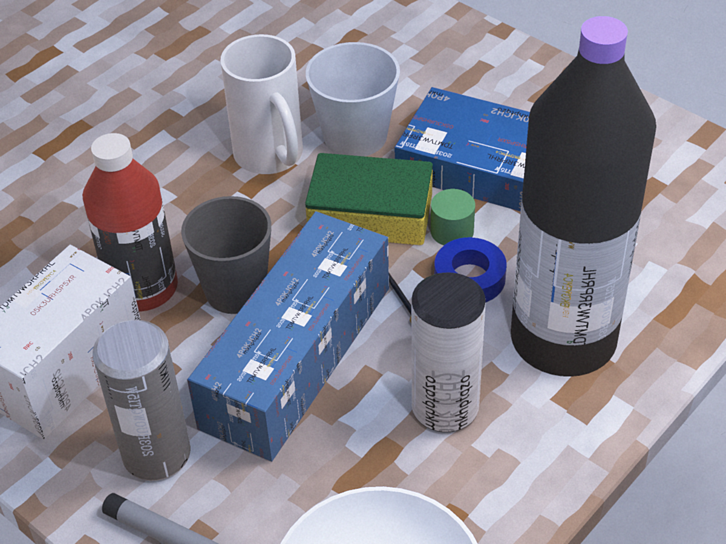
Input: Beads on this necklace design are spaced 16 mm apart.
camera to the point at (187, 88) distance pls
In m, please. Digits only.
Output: 1.318
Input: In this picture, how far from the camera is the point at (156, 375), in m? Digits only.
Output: 0.917
